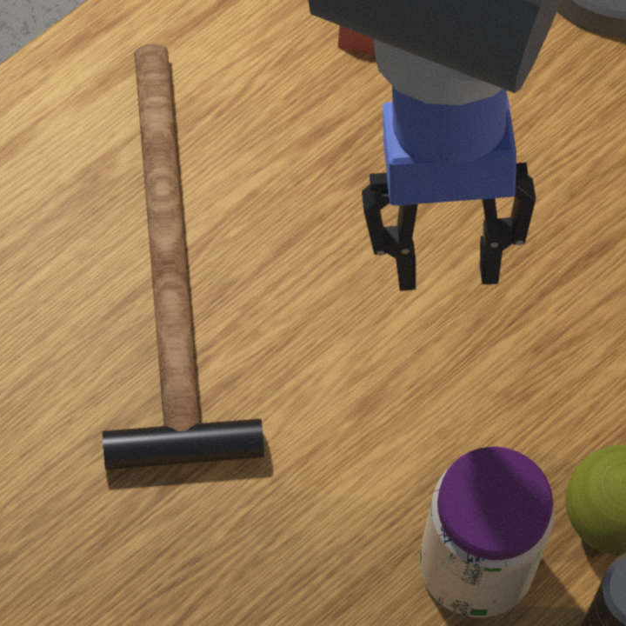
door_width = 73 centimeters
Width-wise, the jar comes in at 8 centimeters.
